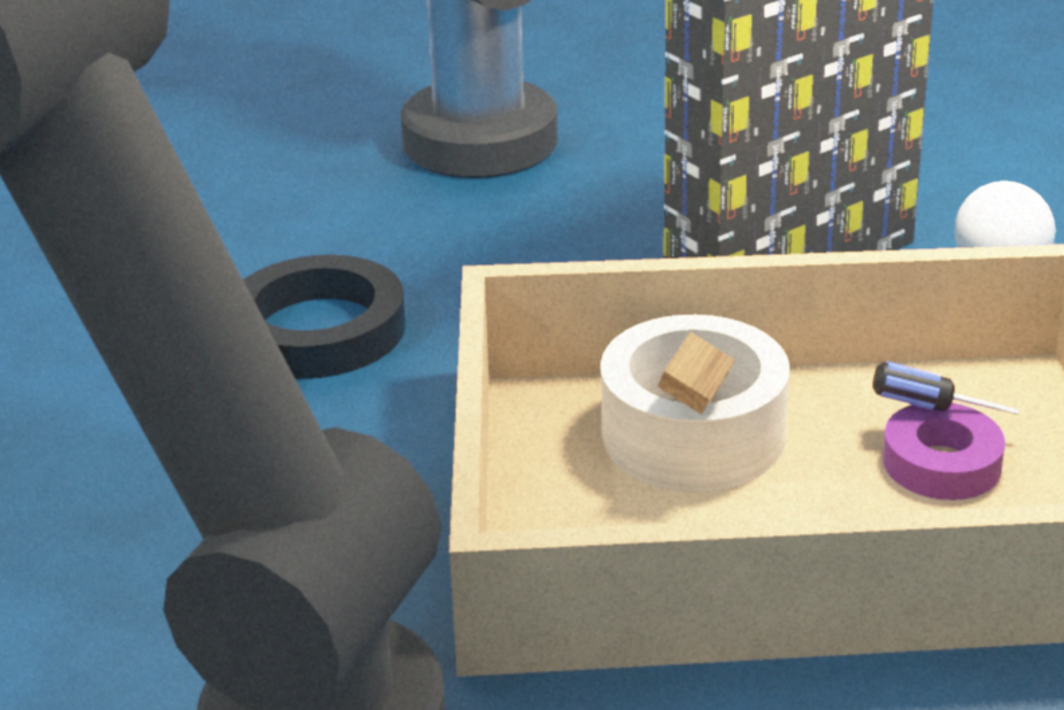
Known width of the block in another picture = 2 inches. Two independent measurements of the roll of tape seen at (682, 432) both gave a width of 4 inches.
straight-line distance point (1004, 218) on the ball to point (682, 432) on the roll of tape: 12 inches
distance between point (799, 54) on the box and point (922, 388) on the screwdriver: 9 inches
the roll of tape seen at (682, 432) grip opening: 4 inches
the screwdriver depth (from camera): 37 inches
